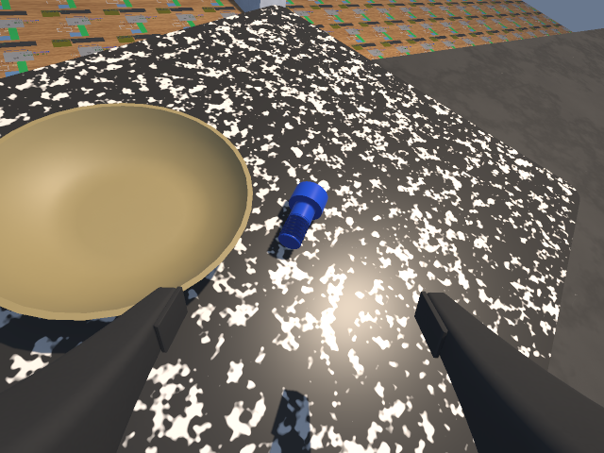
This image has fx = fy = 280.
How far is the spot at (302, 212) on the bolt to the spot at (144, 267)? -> Roughly 9.9cm.
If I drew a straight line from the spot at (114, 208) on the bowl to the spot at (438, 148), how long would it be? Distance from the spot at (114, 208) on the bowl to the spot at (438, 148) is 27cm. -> You said it's 27cm.
